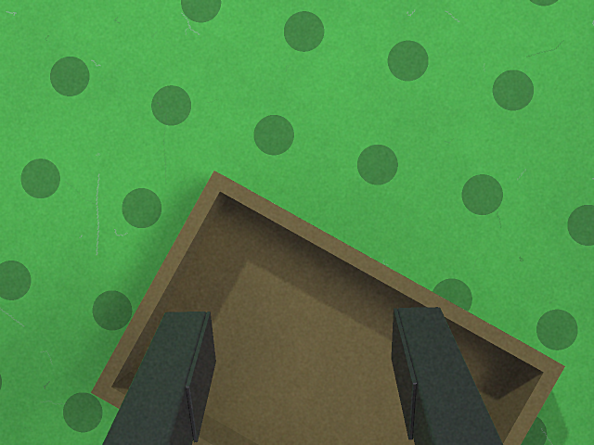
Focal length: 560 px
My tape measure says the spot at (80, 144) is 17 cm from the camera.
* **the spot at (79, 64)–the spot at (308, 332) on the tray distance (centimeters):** 11
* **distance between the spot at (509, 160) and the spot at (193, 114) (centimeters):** 10
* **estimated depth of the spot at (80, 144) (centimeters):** 17
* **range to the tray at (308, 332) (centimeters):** 17
